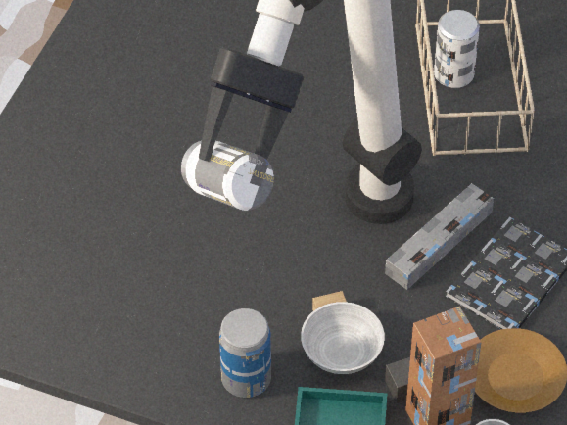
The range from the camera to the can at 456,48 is 312 cm.
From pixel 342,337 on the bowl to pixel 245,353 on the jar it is 20 cm.
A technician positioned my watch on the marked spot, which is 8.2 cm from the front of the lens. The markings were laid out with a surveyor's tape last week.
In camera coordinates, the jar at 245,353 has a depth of 274 cm.
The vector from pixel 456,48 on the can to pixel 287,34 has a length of 53 cm.
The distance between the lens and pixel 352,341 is 289 cm.
